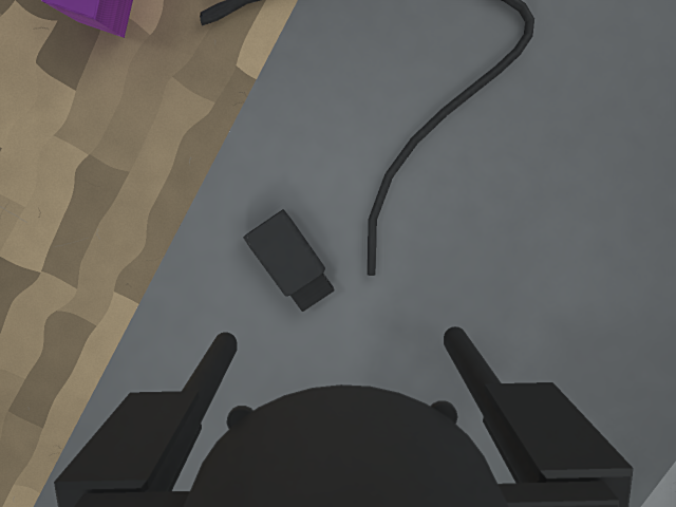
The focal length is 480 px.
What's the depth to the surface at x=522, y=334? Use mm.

about 272 mm

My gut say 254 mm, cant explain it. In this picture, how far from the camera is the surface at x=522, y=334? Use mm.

about 272 mm

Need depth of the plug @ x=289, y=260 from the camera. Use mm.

about 245 mm

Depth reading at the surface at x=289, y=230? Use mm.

about 242 mm

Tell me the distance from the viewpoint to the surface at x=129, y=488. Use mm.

about 90 mm

